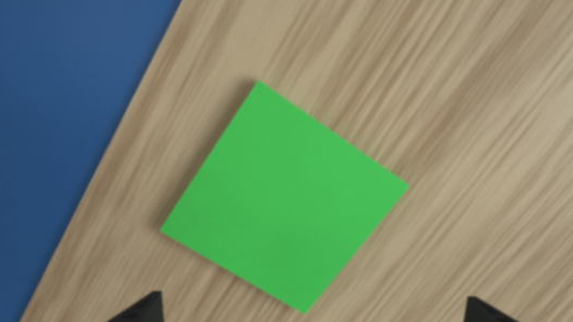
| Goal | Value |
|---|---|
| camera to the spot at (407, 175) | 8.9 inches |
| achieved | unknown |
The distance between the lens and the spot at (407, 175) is 7.9 inches.
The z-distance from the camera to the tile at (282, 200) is 7.8 inches.
